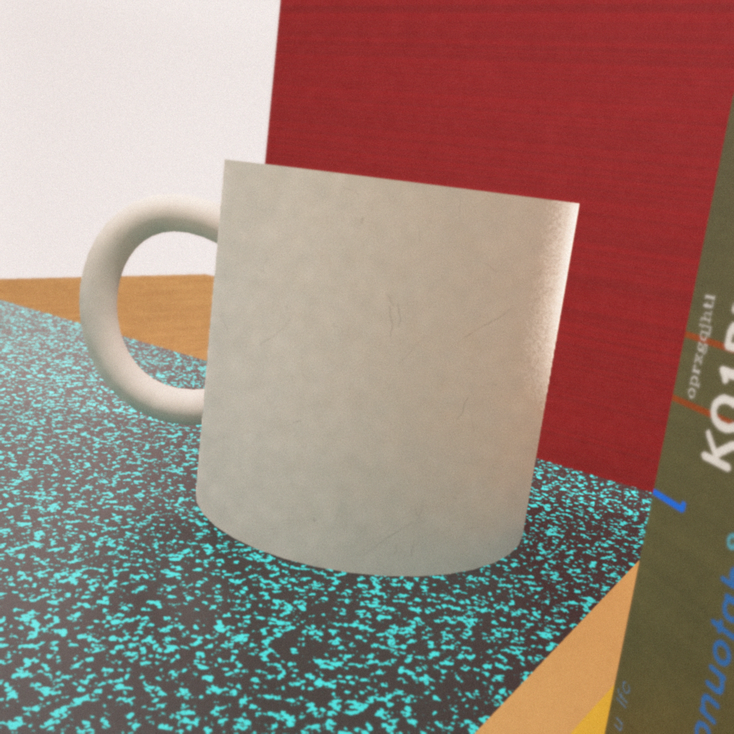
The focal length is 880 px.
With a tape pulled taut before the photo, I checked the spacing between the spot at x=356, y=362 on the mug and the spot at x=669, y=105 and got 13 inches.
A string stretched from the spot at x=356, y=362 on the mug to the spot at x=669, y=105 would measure 13 inches.
